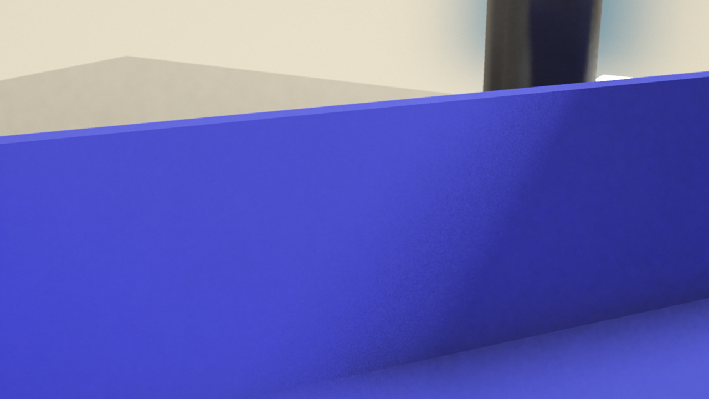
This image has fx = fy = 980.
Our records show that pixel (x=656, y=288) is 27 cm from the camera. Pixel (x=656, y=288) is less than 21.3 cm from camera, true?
no
